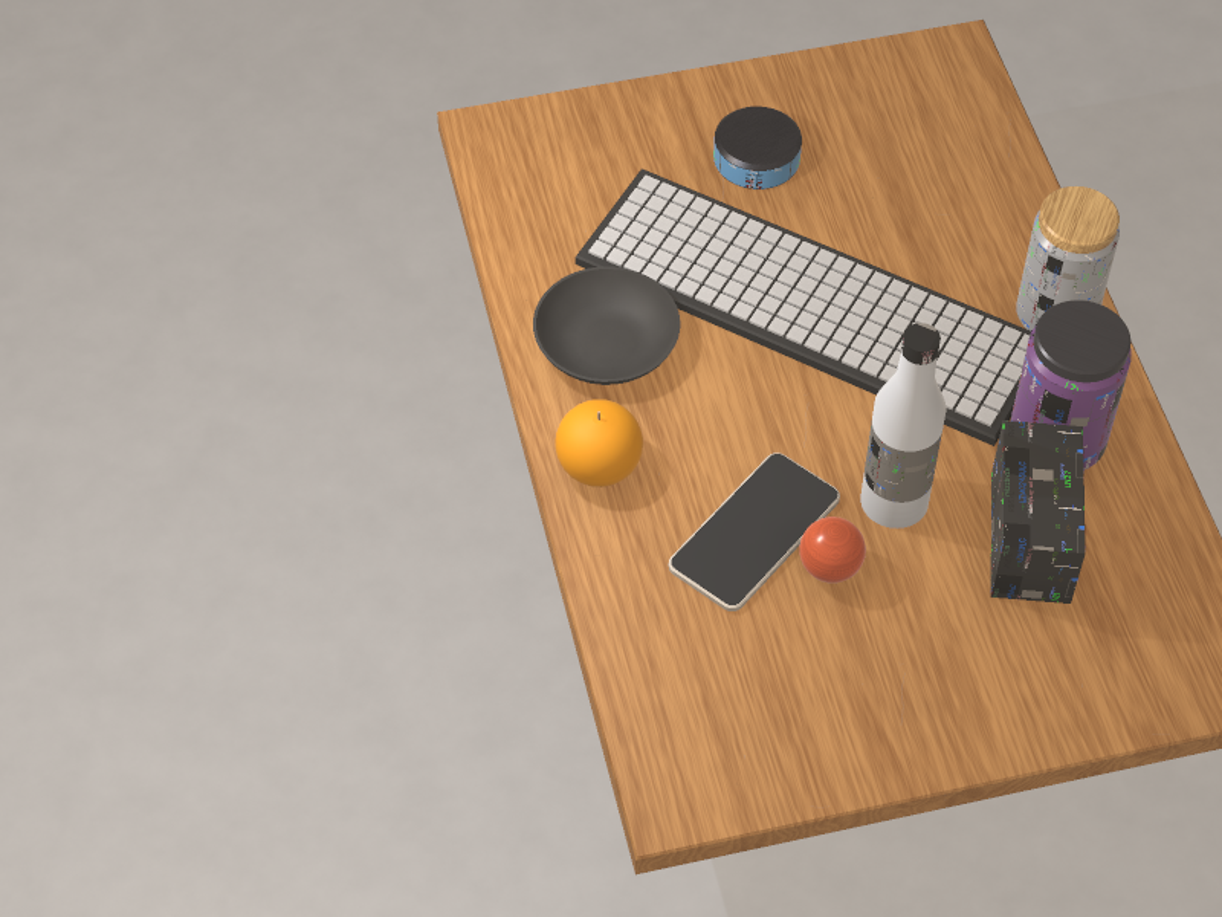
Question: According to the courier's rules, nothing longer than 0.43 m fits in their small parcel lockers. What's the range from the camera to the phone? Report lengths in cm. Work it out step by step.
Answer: True span ≈ 7.7 cm
Endpoints: (723, 502), (785, 560)
Span in pixels = sqrt((785 - 723)^2 + (560 - 502)^2) = 85 px
Focal length ≈ 2420 px
Distance from the camera = focal length * true span / span in pixels = 2420 * 7.7 / 85 = 219.2 cm
